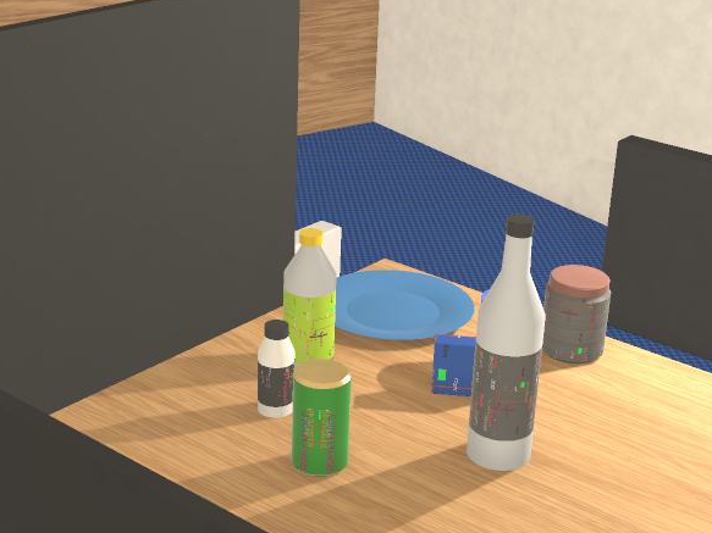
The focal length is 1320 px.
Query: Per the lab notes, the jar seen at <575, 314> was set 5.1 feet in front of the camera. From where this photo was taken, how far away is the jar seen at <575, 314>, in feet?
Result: 5.1 feet
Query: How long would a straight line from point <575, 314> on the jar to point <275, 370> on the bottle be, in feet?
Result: ~1.2 feet
